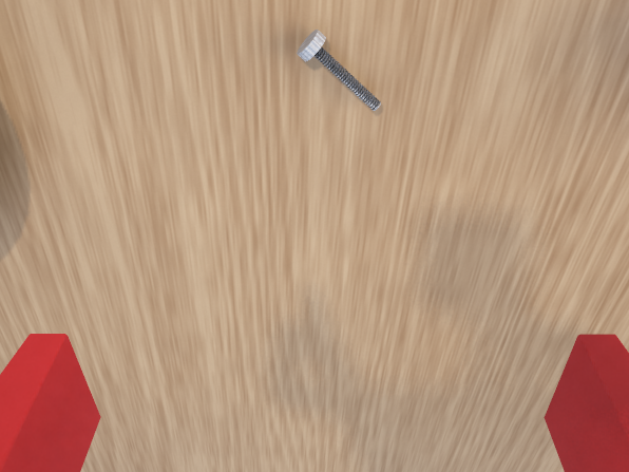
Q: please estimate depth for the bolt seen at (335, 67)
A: Around 208 millimetres
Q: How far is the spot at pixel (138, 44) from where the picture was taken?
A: Around 213 millimetres
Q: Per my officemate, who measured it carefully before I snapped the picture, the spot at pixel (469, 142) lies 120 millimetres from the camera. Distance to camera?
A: 120 millimetres
